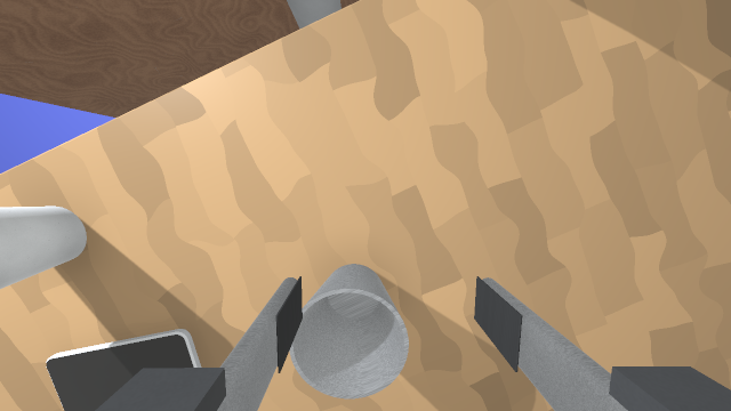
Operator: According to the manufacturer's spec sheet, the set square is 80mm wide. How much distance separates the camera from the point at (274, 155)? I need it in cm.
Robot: Depth: 24cm.
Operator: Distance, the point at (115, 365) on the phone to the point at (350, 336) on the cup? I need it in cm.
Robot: 24.3cm or so.
